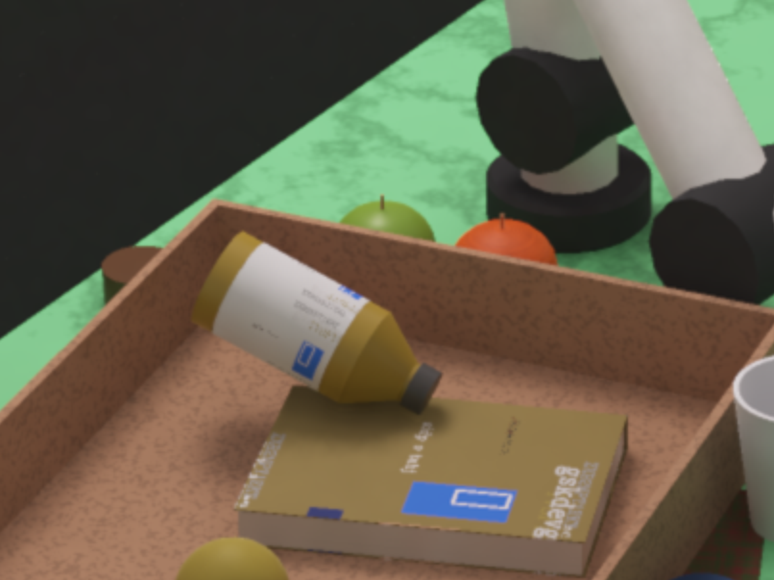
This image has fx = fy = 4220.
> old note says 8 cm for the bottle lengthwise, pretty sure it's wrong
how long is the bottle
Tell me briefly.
15 cm, roughly.
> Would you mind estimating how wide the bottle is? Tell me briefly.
6 cm, roughly.
